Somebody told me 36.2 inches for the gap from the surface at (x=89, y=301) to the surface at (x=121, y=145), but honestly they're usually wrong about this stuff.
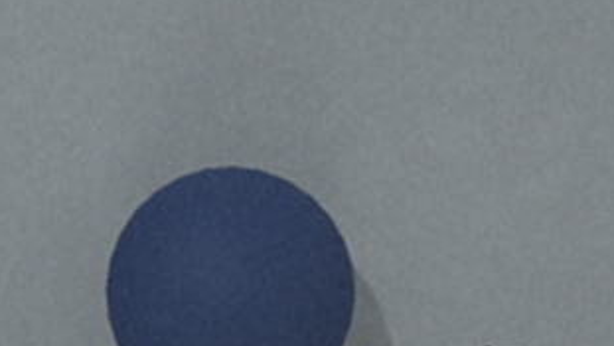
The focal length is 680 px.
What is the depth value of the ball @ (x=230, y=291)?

5.9 inches or so.

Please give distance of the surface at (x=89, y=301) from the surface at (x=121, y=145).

It comes to 2 inches.

